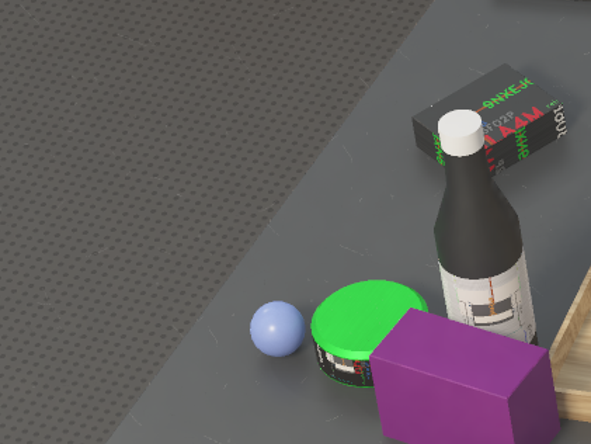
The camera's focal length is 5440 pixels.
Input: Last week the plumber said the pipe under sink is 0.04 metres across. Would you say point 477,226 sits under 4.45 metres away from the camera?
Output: yes
